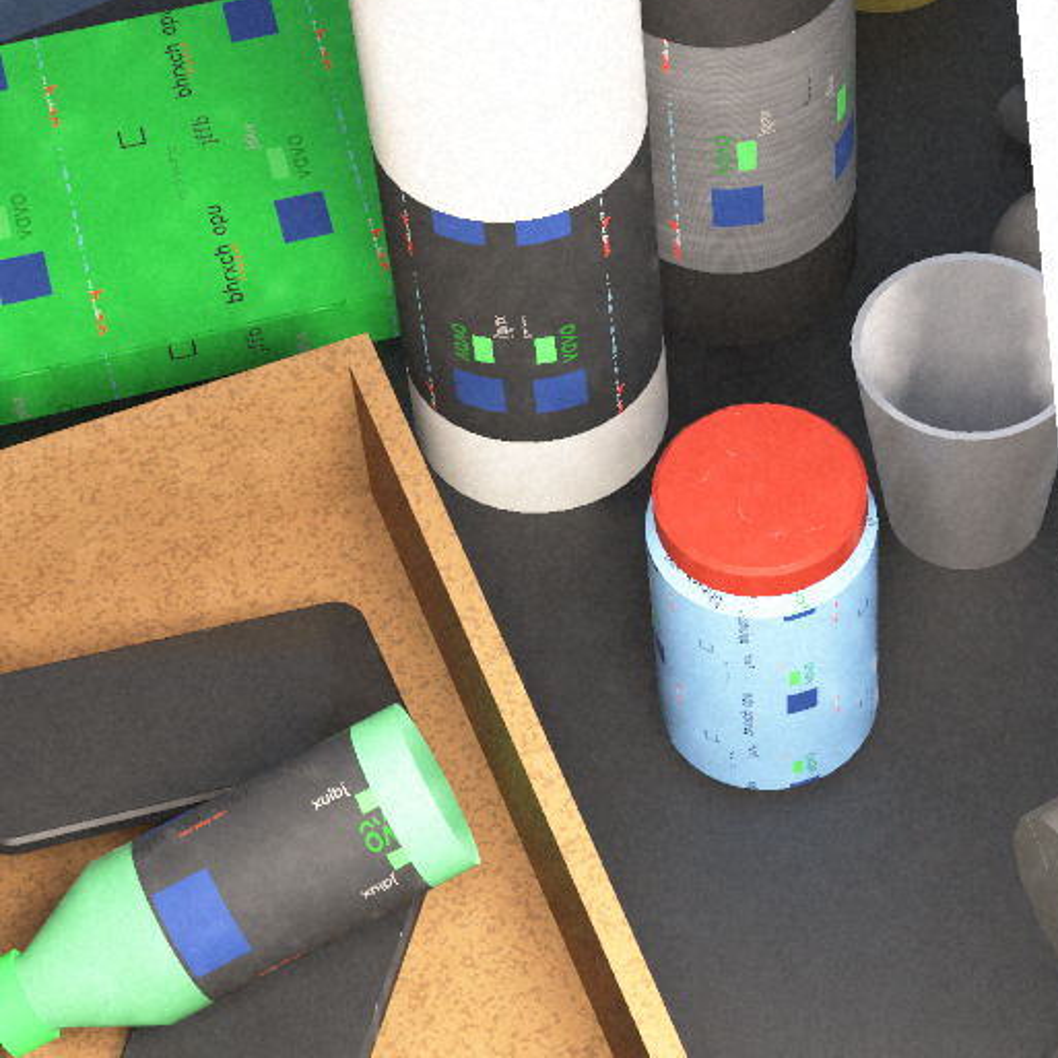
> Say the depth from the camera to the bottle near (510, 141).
1.2 m.
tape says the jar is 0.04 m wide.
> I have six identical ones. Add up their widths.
0.24 m.
